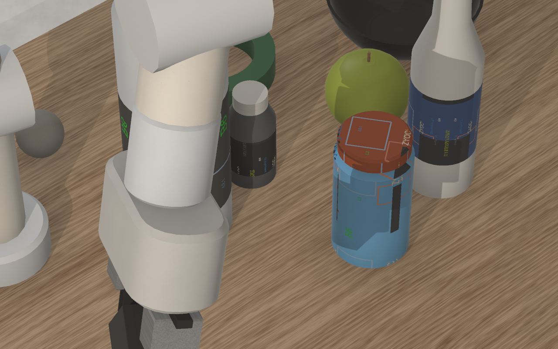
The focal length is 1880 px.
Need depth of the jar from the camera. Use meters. 1.49m
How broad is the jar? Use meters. 0.06m
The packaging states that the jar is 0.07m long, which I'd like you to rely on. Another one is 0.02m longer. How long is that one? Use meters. 0.09m
